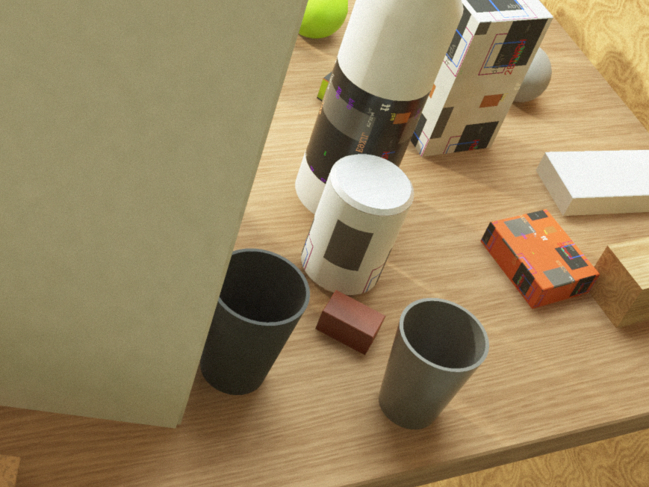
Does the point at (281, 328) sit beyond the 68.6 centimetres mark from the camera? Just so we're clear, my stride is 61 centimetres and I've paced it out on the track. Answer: Yes.
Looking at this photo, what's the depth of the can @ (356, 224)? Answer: 97.4 centimetres.
